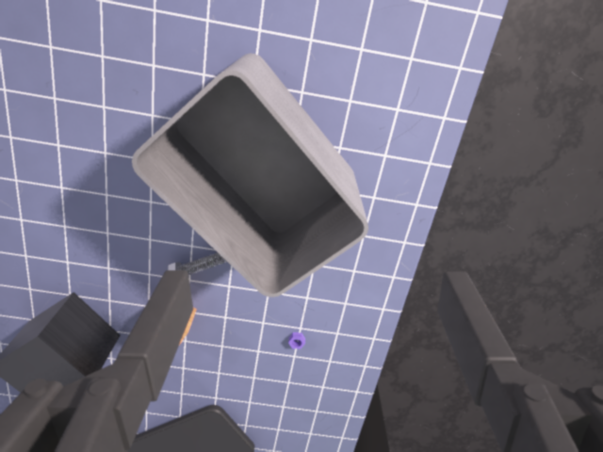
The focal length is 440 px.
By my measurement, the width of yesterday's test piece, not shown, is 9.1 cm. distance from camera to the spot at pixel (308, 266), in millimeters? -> approx. 266 mm
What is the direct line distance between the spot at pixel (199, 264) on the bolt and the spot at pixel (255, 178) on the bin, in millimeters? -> approx. 83 mm
